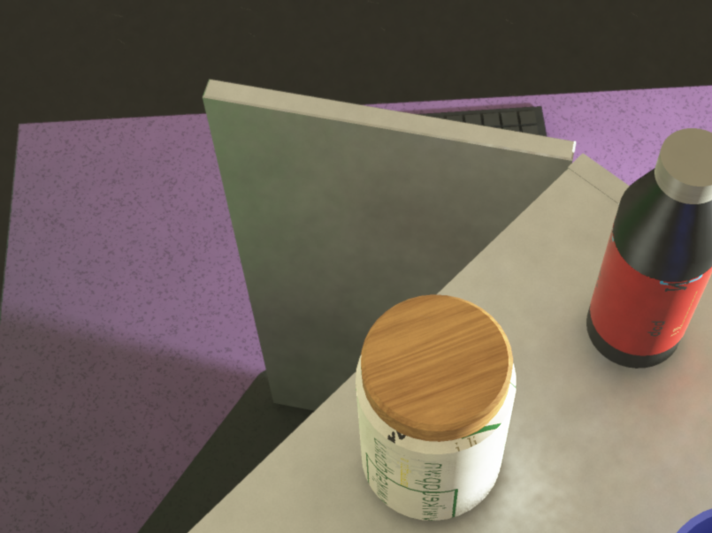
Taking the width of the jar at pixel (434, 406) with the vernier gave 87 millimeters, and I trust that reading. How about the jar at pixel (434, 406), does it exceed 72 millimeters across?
yep
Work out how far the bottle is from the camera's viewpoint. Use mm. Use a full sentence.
The bottle is at a depth of 690 millimeters.
